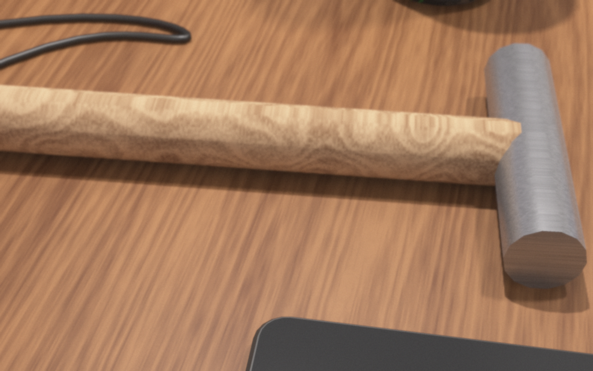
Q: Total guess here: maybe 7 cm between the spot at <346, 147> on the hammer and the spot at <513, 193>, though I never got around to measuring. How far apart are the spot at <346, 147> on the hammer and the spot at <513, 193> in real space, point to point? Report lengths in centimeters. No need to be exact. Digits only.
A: 6
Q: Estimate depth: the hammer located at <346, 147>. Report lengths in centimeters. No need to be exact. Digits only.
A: 35
